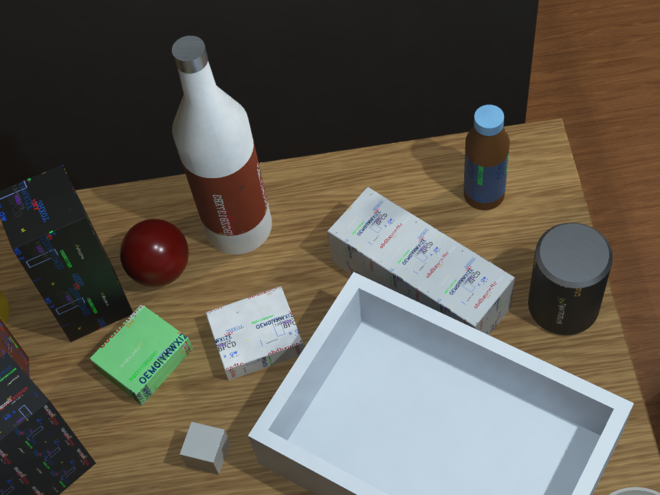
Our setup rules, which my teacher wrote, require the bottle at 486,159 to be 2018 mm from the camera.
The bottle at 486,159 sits 1171 mm from the camera.
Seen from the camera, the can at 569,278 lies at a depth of 1077 mm.
